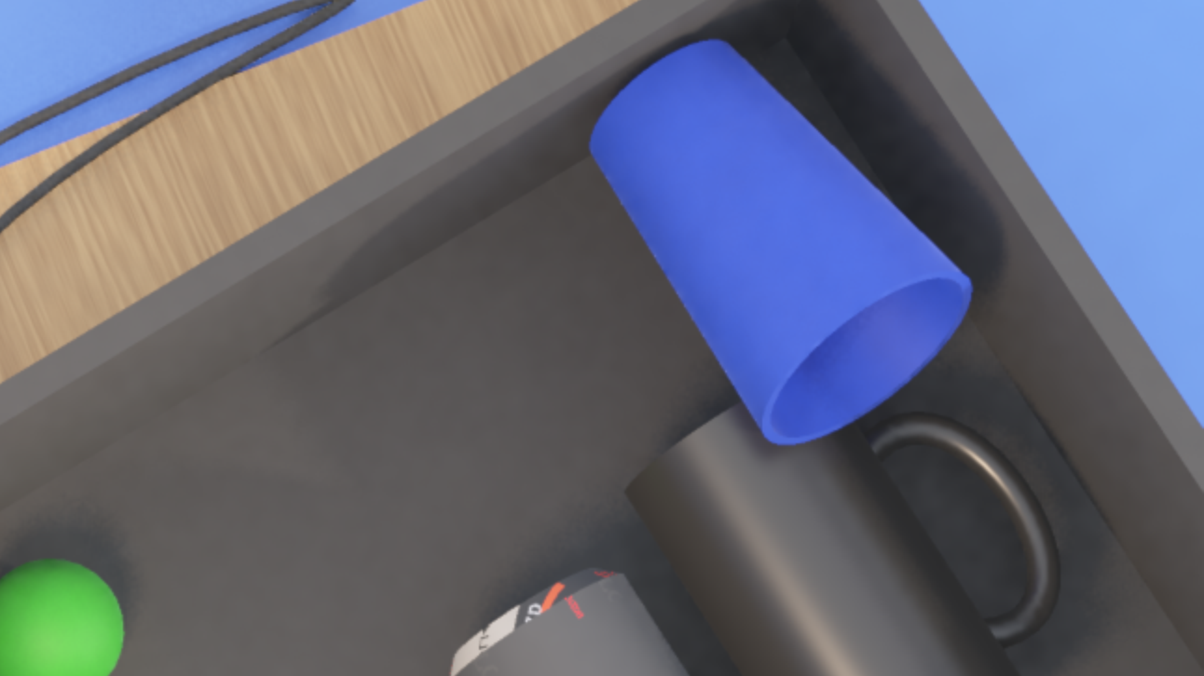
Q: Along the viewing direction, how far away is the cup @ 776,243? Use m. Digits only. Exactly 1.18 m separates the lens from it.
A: 1.18
